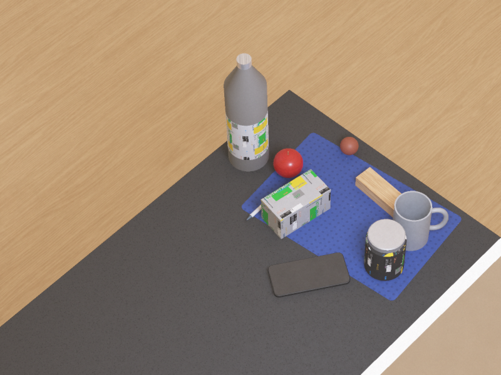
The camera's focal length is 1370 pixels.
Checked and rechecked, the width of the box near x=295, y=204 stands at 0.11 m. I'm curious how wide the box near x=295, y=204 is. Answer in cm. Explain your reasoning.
True span ≈ 11.0 cm (your figure)
There's nothing to calculate: the width is 11.0 cm.
